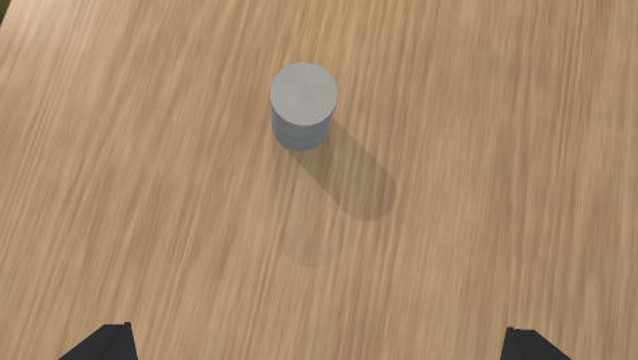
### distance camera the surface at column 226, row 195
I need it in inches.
Roughly 10.2 inches

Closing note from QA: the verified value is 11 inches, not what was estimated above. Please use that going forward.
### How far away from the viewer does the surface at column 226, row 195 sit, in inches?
11 inches

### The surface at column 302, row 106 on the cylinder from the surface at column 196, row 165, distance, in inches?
Roughly 3.1 inches

